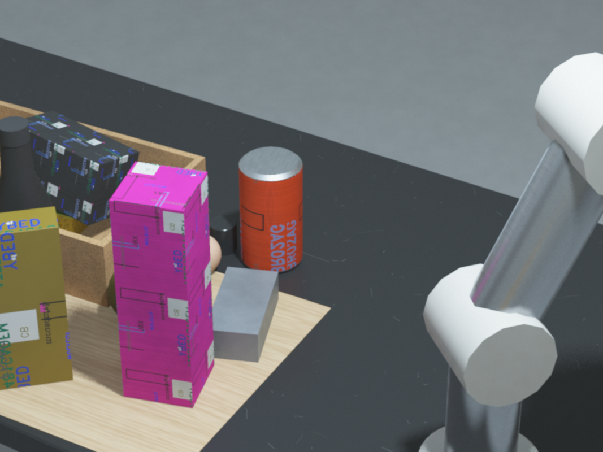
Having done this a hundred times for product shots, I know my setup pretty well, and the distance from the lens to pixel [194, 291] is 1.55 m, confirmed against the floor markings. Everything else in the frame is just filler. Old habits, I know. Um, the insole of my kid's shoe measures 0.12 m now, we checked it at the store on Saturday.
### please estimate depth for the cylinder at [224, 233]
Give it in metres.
The depth is 1.8 m.

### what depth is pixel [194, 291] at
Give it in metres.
That's given as 1.55 m.

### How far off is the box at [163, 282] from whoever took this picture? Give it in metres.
1.53 m.

